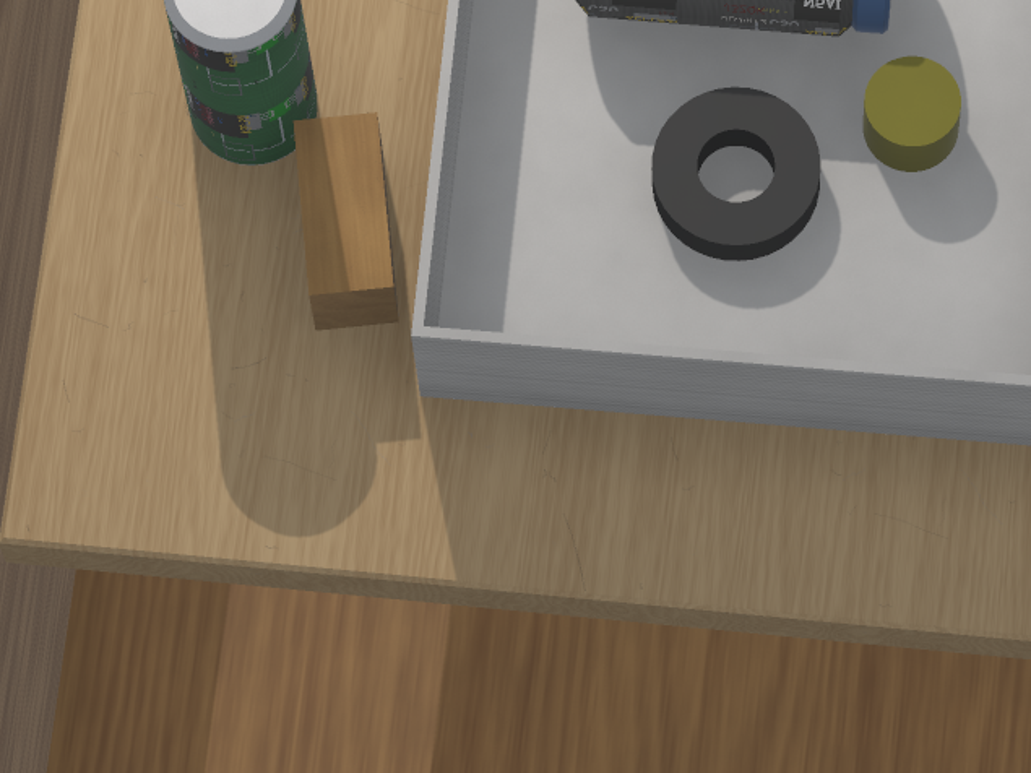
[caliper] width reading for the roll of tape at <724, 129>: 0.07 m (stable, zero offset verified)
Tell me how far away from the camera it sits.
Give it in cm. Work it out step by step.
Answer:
Real size = 7.0 cm (from the question)
Edges: (651, 174), (819, 174)
Size in the image = 819 - 651 = 168 px
Focal length ~ 6190 px
Depth = focal length * real size / size in the image = 6190 * 7.0 / 168 = 257.9 cm
